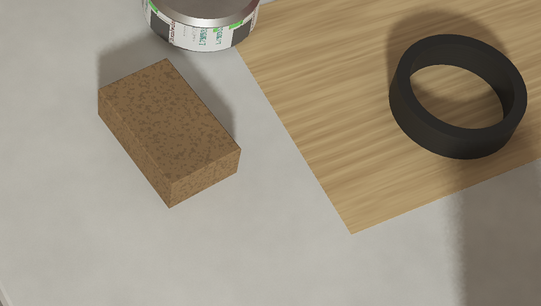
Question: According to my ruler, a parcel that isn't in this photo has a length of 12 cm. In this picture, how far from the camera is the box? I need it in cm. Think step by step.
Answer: Real span: about 9.2 cm
Edges: (127, 75), (210, 186)
Apparent span = sqrt((210 - 127)^2 + (186 - 75)^2) = 139 px
Focal length: about 990 px
Distance = focal length * real span / apparent span = 990 * 9.2 / 139 = 65.5 cm
